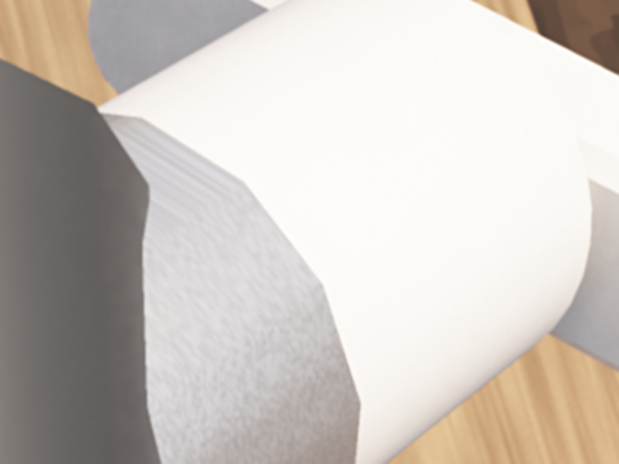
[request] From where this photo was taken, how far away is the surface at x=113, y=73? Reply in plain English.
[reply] I'd say 514 mm.
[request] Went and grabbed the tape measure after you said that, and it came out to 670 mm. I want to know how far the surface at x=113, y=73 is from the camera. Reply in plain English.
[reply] The depth is 670 mm.
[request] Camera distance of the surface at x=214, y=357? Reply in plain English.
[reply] It's 514 mm away.
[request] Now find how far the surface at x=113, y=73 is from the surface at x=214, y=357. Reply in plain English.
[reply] 166 mm
